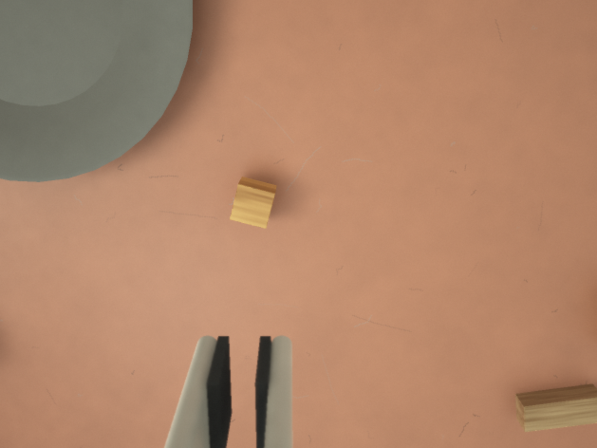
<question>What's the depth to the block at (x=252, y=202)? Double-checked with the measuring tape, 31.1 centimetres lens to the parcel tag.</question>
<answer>34.5 centimetres.</answer>
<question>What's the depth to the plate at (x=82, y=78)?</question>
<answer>34.3 centimetres.</answer>
